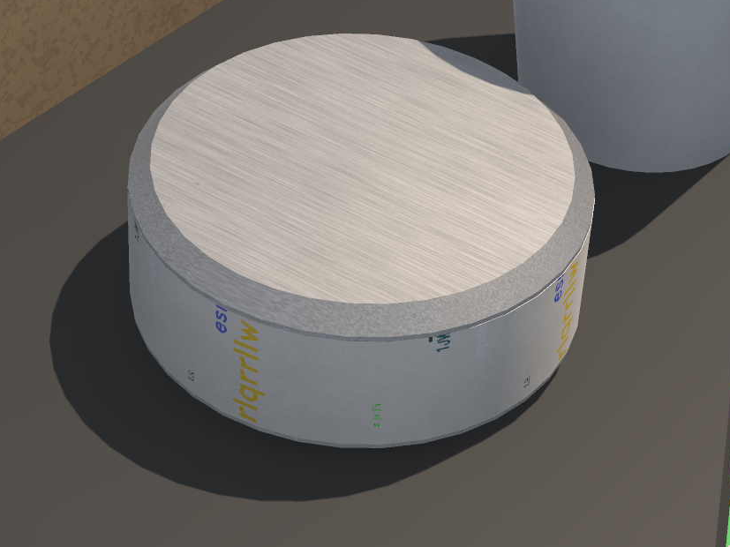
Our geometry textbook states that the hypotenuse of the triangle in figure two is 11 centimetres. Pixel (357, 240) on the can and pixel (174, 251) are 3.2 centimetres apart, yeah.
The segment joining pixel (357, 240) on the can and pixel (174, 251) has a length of 3.2 centimetres.
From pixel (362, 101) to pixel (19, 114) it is 8.2 centimetres.
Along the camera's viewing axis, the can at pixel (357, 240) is 43.7 centimetres out.
